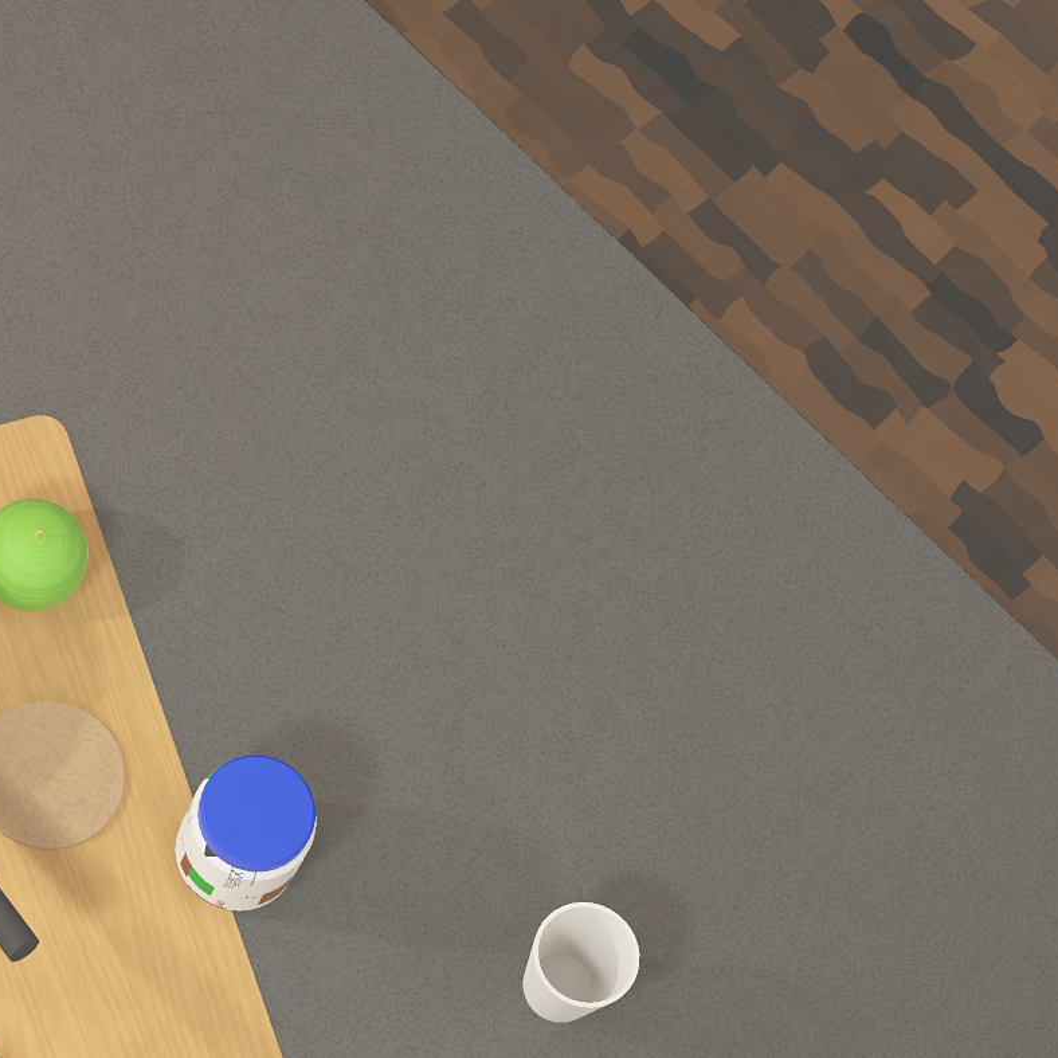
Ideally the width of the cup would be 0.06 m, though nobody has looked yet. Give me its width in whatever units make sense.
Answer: My estimate is 0.08 m.
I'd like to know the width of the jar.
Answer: Something like 0.08 m.
